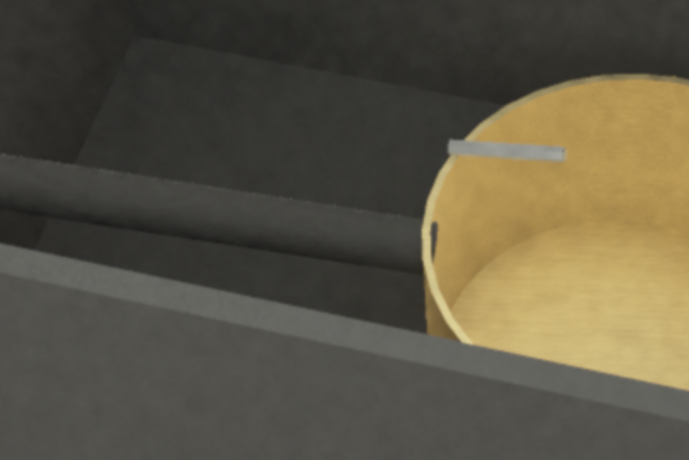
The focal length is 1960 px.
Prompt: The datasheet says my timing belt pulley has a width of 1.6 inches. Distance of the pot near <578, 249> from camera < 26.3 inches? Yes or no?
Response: no

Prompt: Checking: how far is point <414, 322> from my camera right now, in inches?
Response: about 33.6 inches

